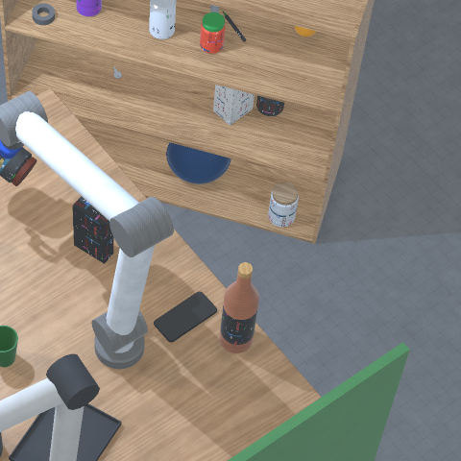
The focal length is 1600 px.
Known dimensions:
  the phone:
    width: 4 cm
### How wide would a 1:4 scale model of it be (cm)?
1

